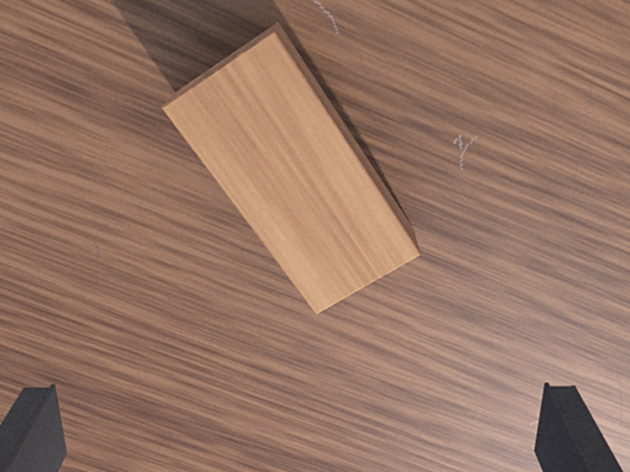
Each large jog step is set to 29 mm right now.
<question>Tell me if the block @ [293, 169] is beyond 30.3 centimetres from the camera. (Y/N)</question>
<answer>N</answer>
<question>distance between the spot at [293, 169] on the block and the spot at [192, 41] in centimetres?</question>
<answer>About 5.6 centimetres</answer>
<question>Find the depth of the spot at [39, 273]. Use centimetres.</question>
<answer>About 27.8 centimetres</answer>
